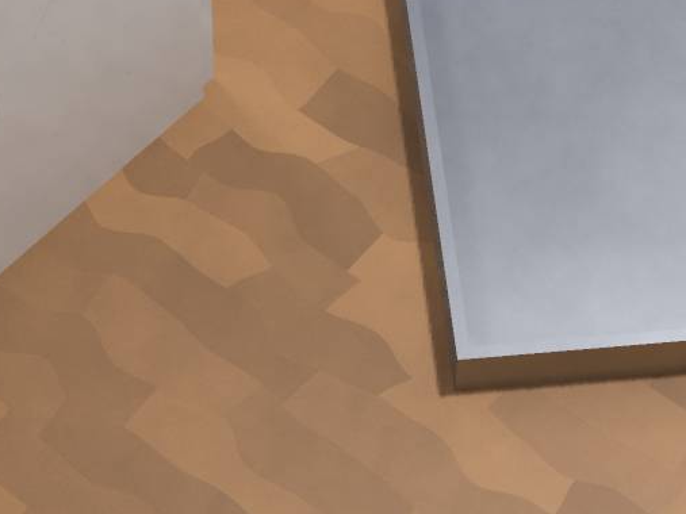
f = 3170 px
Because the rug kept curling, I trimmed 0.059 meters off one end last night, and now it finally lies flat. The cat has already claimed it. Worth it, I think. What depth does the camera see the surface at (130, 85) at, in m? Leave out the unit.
1.062
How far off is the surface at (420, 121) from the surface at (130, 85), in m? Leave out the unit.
0.104
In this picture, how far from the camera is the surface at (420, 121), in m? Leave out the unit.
1.095
